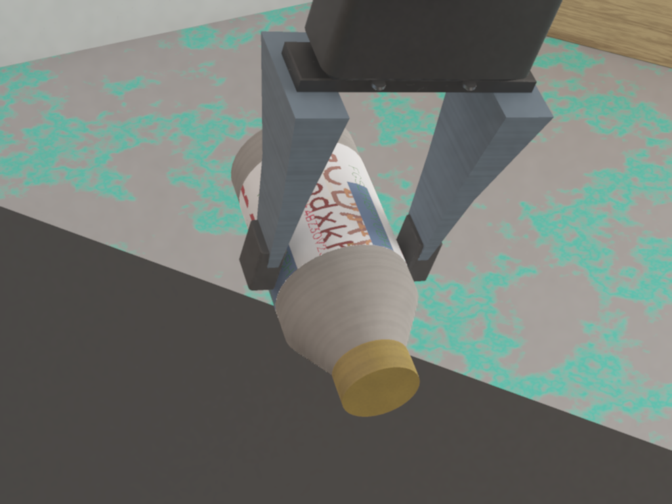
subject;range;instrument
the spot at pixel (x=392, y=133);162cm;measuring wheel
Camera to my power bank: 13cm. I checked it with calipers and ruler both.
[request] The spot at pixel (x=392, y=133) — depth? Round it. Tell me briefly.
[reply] That's given as 162cm.
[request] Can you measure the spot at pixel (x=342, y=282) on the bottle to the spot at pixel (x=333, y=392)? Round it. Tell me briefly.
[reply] 24cm
